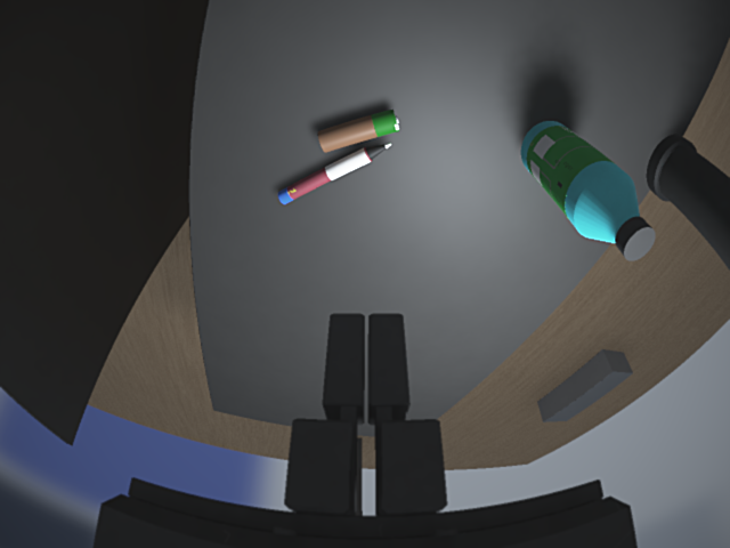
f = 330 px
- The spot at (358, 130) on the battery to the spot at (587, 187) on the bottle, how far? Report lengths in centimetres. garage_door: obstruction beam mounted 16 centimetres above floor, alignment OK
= 19.1
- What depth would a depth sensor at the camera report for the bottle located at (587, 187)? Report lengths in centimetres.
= 19.7
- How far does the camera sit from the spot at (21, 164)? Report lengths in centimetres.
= 29.1
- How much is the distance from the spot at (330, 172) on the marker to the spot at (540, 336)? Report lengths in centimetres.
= 211.3
